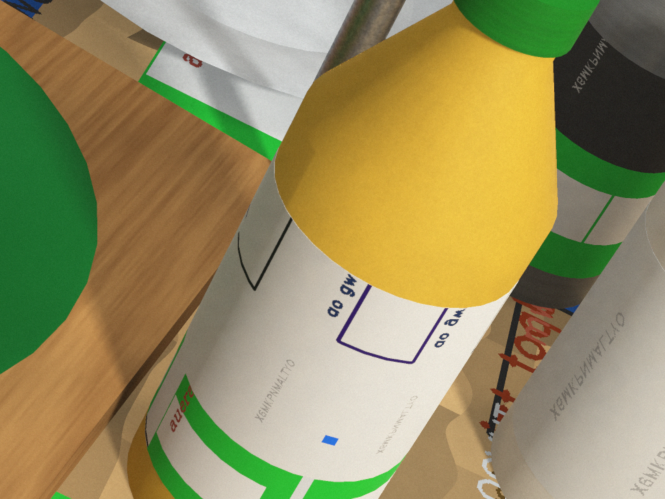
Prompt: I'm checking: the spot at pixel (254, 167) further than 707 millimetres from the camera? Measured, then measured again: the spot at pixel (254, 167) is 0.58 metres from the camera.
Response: No.

